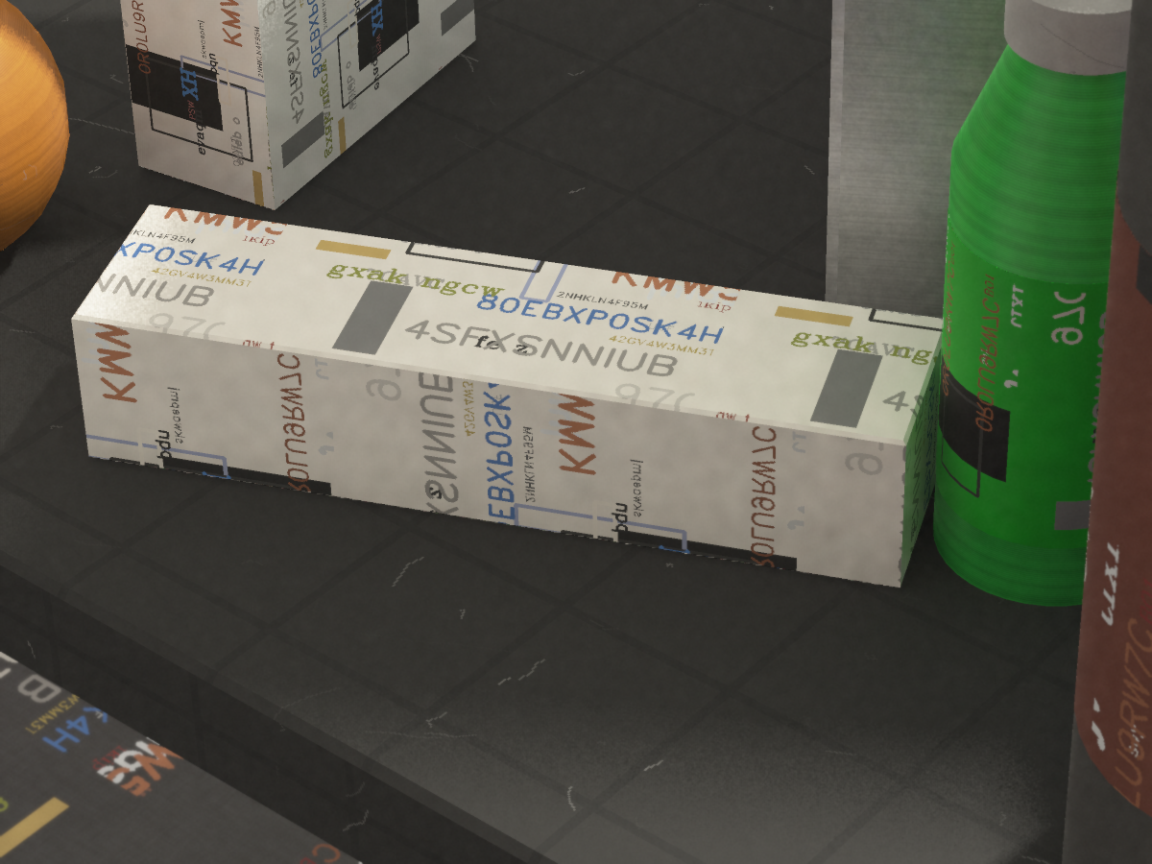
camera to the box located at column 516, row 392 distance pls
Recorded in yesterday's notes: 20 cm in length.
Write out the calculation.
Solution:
Physical size = 20.0 cm (as stated)
Edges: (72, 329), (935, 455)
Size in pixels = √((935 − 72)² + (455 − 329)²) = 872 px
Focal length ≈ 3620 px
Distance from the camera = focal length × physical size / size in pixels = 3620 × 20.0 / 872 = 83.0 cm
